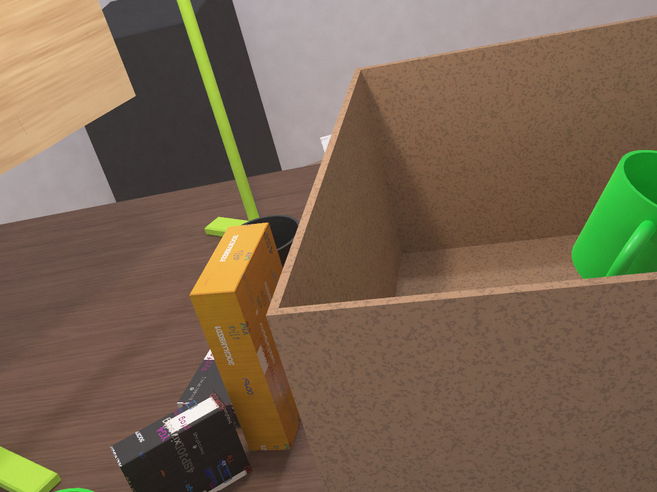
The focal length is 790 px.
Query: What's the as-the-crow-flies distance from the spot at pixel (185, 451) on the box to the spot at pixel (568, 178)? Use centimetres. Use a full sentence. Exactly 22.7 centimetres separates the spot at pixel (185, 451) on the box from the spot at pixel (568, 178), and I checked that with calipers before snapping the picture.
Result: From the spot at pixel (185, 451) on the box to the spot at pixel (568, 178) it is 22.7 centimetres.
